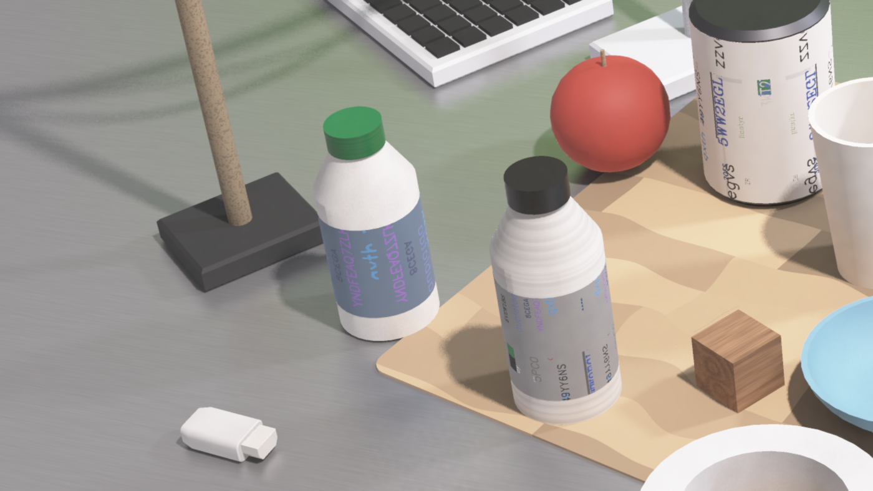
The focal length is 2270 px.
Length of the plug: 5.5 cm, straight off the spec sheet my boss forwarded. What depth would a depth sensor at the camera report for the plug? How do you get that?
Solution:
Actual span = 5.5 cm (your figure)
Opposite edges: (184, 423), (274, 447)
Apparent span = sqrt((274 - 184)**2 + (447 - 423)**2) = 93 px
Distance from the camera = focal length * actual span / apparent span = 2270 * 5.5 / 93 = 134.2 cm
